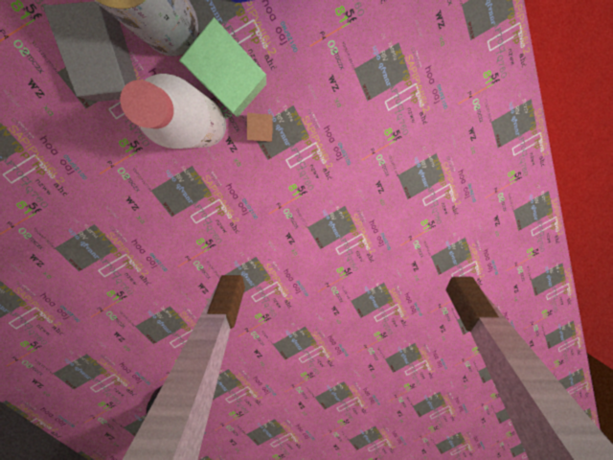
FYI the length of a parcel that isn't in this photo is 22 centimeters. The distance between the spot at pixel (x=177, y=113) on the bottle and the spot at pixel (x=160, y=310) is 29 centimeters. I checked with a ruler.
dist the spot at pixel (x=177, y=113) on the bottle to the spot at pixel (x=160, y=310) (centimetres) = 29
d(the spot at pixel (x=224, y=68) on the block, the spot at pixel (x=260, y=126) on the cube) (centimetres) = 6
